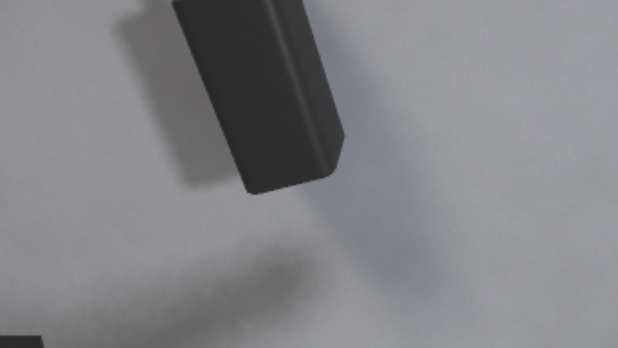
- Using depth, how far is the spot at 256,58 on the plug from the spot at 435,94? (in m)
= 0.053
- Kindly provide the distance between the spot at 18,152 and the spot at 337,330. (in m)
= 0.105
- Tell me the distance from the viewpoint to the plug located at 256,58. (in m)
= 0.146
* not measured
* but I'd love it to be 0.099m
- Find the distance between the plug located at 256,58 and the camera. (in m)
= 0.146
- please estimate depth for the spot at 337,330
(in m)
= 0.207
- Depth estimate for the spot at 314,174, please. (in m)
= 0.155
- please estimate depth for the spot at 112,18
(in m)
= 0.181
